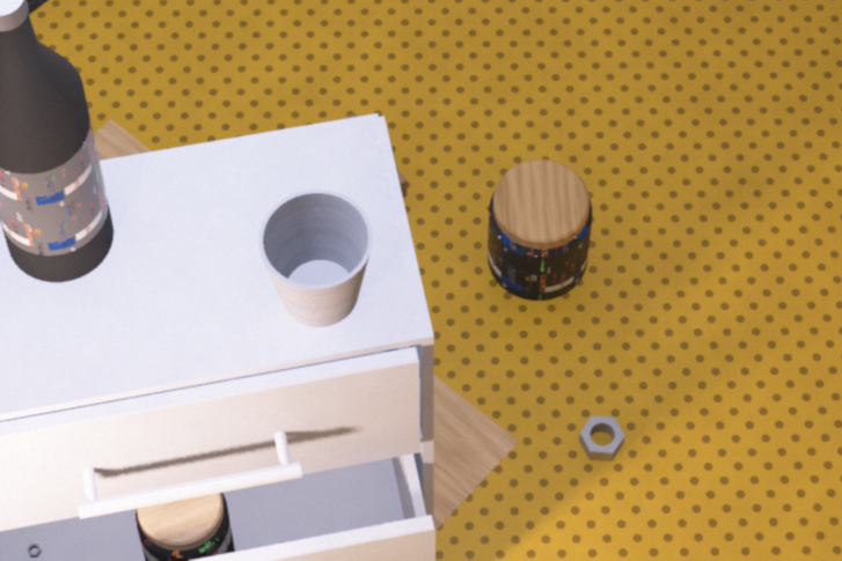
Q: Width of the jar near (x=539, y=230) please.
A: 0.3 feet.
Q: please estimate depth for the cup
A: 5.8 feet.
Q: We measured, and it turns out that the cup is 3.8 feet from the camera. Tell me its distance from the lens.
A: 3.8 feet.
